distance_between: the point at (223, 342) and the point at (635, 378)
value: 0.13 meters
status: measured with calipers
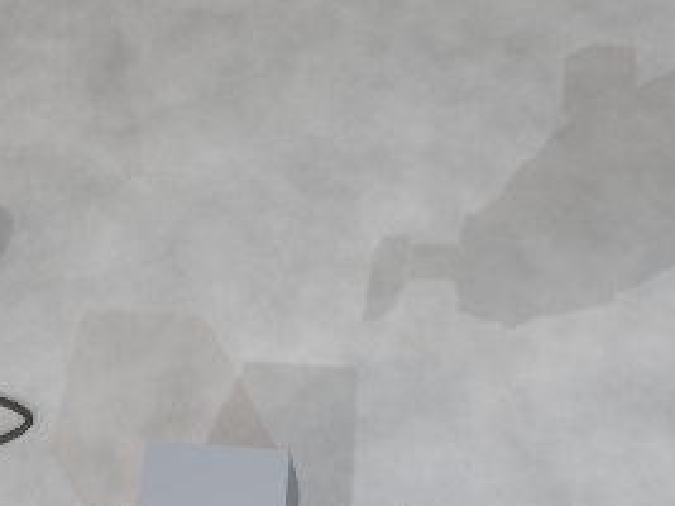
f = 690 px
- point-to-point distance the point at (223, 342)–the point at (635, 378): 0.13 meters.
